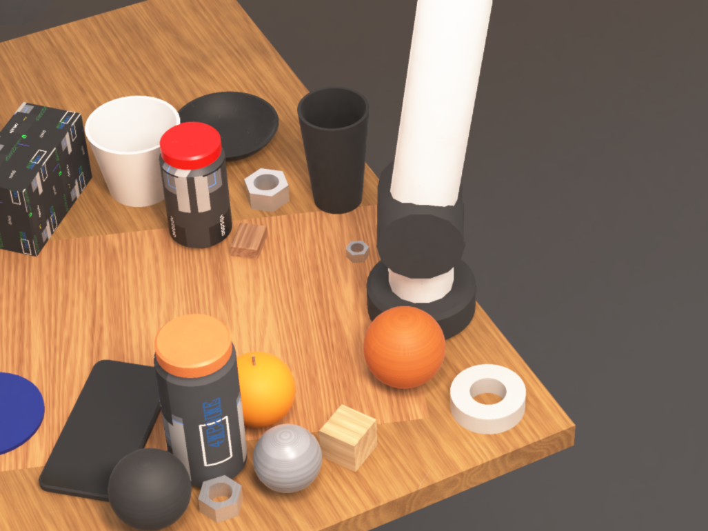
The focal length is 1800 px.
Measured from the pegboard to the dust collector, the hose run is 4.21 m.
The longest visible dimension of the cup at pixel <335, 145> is 0.12 m.
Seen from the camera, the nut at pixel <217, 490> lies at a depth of 1.48 m.
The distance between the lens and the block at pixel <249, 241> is 1.69 m.
